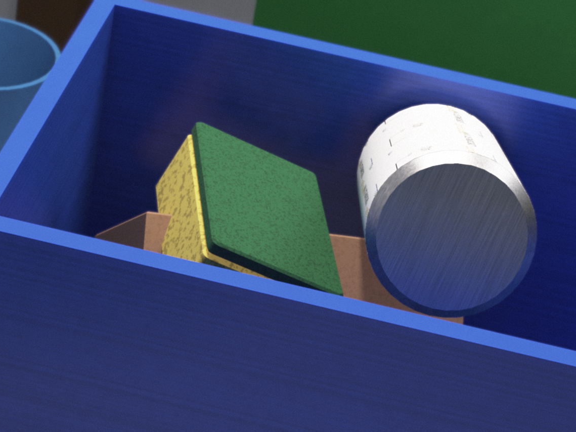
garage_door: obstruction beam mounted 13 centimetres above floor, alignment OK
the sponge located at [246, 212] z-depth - 75 centimetres
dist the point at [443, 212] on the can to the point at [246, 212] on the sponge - 9 centimetres
